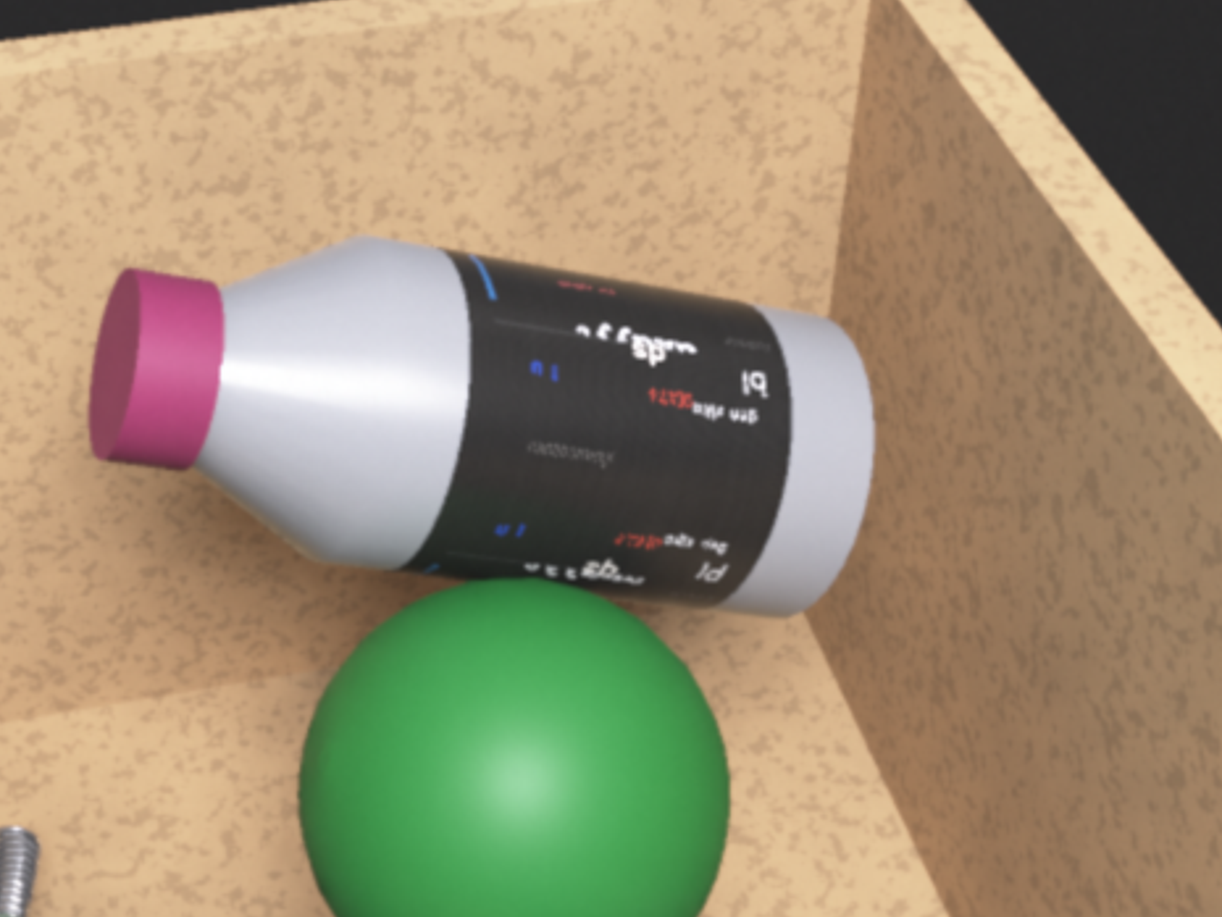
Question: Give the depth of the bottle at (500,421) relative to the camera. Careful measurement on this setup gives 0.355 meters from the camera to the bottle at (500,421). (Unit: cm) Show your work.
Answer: Depth = 35.5 cm, as given
No estimate is needed, so the answer is 35.5 cm.
